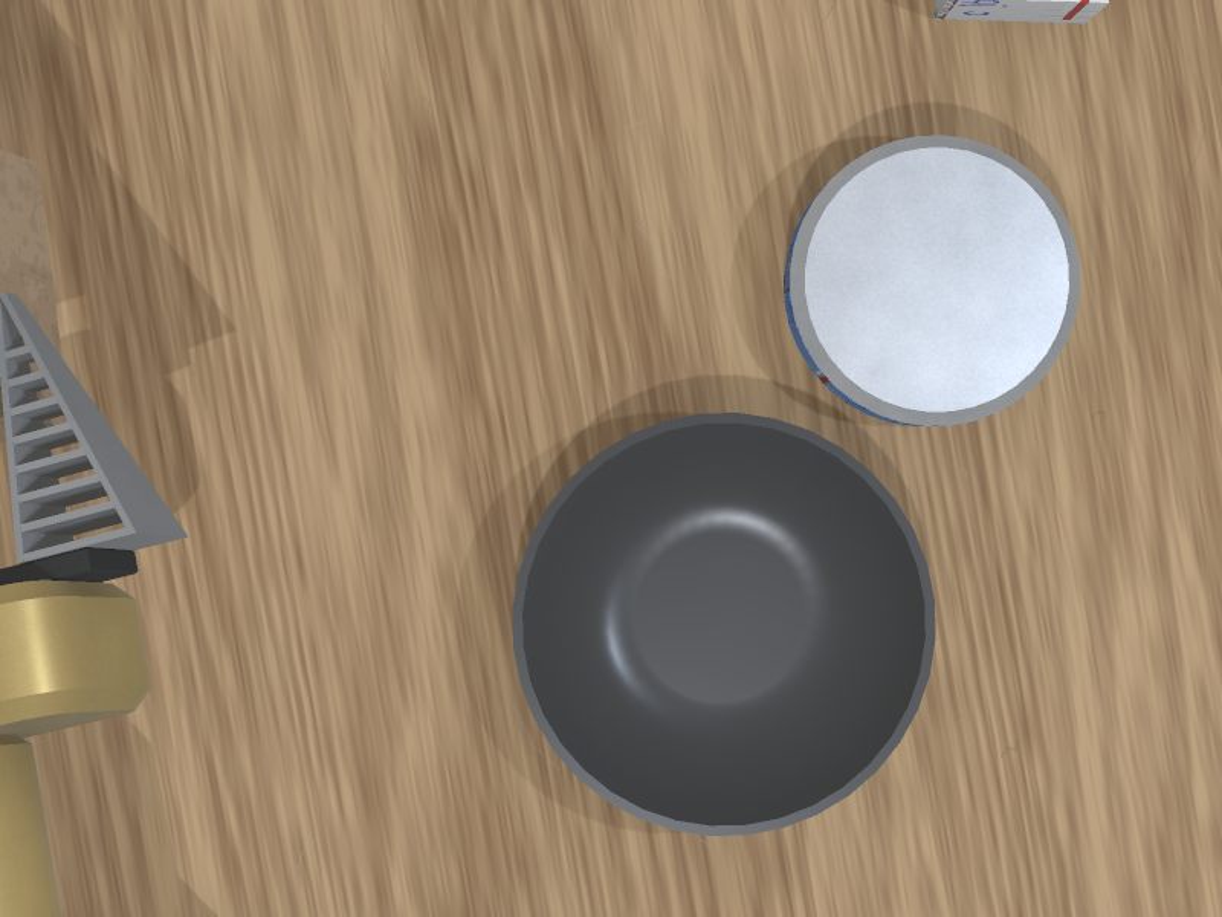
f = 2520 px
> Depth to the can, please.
approximately 733 mm
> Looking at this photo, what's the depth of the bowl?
approximately 765 mm
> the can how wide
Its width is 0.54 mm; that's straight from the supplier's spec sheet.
About 86 mm, going by the photo. Is 0.54 mm a typo?
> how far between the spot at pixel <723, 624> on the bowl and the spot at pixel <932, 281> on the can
approximately 122 mm
